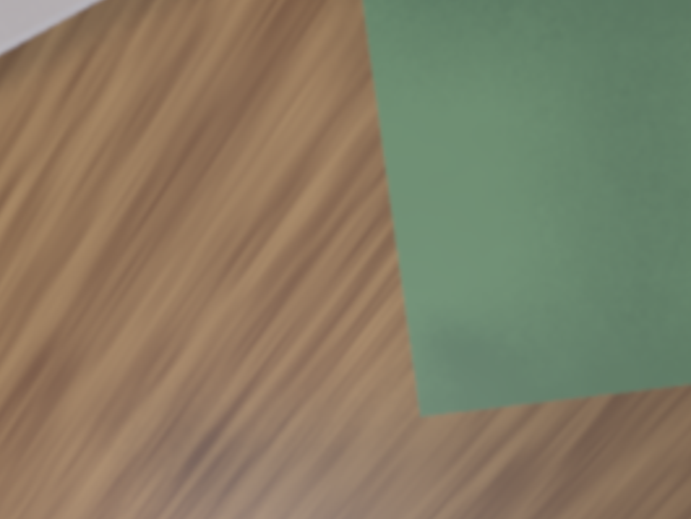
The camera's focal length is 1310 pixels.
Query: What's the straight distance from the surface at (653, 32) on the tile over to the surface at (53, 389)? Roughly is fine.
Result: Roughly 11 cm.
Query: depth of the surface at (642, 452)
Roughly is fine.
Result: That's 22 cm.
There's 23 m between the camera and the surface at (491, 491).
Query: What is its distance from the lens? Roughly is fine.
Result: Roughly 23 cm. The 23 m figure must have the wrong number or unit.
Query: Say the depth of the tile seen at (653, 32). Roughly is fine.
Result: Maybe 18 cm.
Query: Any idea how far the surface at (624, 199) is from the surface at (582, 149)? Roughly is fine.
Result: My estimate is 1 cm.
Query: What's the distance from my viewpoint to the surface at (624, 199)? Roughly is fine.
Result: Roughly 20 cm.
